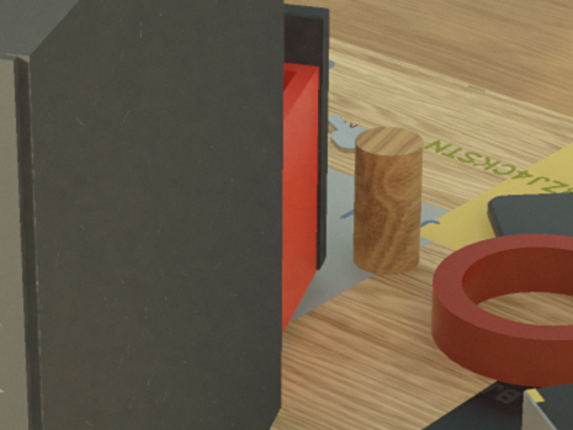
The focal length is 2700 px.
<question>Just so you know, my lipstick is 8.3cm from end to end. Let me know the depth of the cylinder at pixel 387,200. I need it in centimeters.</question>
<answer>127.1</answer>
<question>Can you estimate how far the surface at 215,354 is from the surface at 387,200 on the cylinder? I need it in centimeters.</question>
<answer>23.9</answer>
